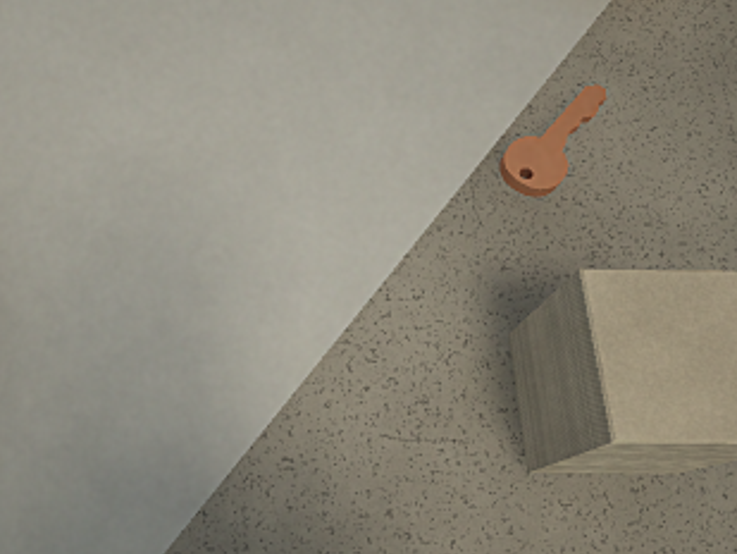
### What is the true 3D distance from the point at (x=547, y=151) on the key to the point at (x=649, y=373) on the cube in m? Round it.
0.09 metres

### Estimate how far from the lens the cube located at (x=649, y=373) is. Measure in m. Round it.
0.12 metres

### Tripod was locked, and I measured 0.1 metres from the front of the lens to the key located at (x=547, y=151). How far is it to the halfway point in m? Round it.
0.05 metres

